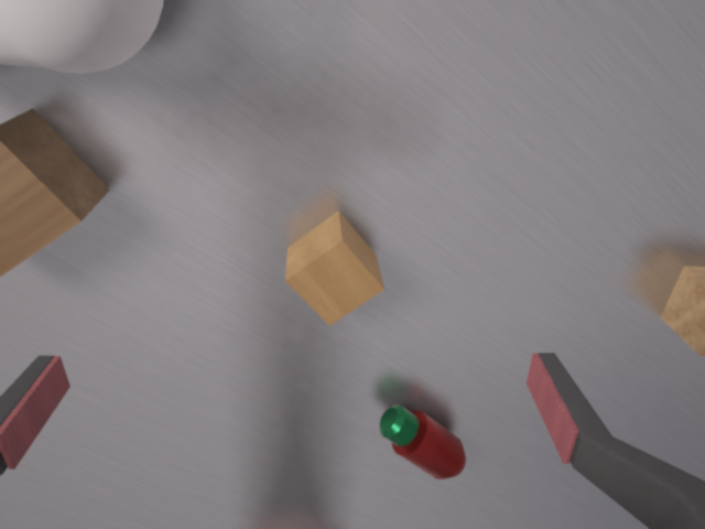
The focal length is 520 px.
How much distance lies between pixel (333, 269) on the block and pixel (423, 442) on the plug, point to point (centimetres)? 10.2 cm.
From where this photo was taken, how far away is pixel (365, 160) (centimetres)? 18.7 cm.
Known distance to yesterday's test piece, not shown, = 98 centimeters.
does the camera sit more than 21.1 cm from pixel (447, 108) No.
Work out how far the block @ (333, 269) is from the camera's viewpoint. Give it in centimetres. 17.9 cm.
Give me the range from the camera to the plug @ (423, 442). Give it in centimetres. 23.1 cm.
